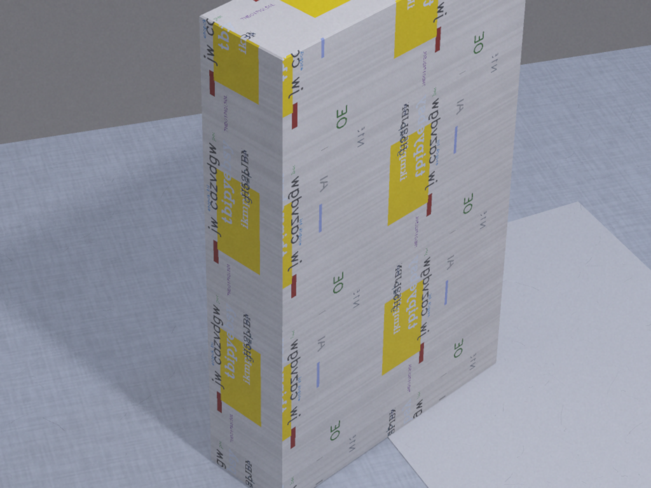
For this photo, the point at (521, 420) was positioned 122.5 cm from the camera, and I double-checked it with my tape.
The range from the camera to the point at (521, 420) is 122.5 cm.
